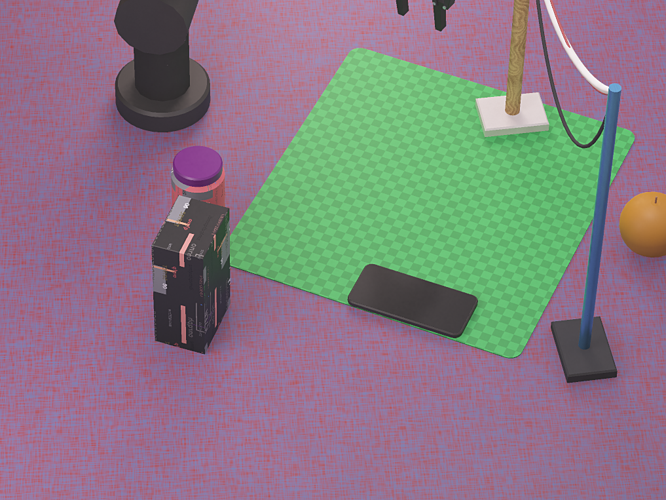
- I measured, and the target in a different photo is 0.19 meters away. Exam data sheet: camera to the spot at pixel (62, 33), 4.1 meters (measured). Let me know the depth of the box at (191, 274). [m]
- roughly 3.59 meters
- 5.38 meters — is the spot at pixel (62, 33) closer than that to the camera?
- yes
